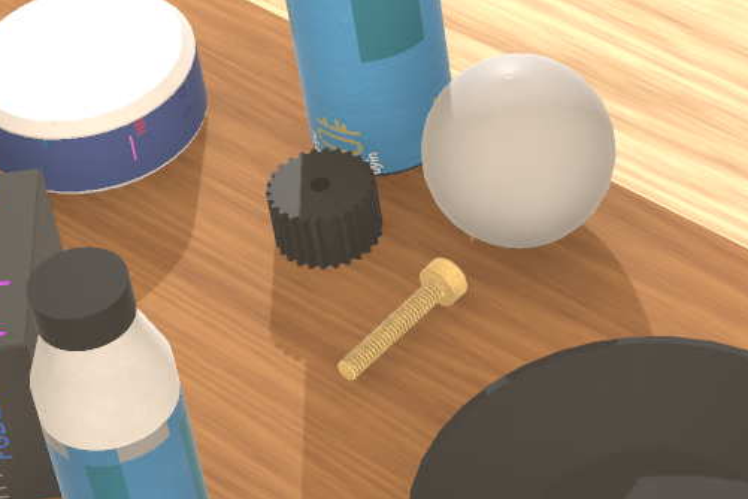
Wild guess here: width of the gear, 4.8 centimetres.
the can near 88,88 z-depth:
101.1 centimetres
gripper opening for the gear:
3.8 centimetres
